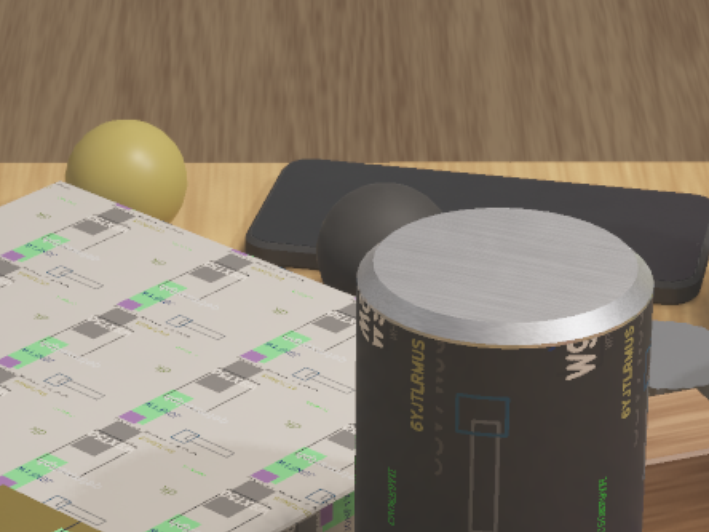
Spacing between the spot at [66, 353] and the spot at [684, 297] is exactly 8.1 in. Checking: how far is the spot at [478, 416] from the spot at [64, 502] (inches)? 5.5 in.
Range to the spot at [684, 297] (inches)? 43.6 in.
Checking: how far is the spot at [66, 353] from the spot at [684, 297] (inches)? 8.1 in.
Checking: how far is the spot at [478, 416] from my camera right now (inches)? 33.9 in.
